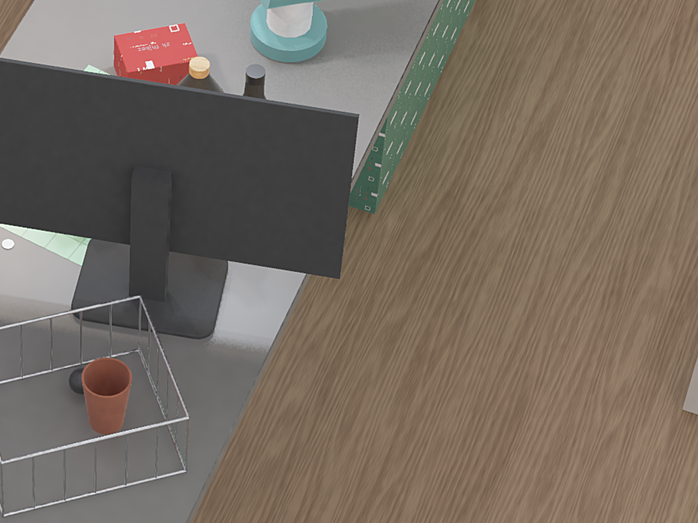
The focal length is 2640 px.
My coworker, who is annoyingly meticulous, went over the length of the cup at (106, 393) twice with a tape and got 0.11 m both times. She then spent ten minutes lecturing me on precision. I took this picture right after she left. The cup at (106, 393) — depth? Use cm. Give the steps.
Real size = 11.0 cm (given)
Opposite edges: (106, 357), (106, 434)
Size in pixels = 434 − 357 = 77 px
Distance = focal length × real size ÷ size in pixels = 2640 × 11.0 ÷ 77 = 377.1 cm
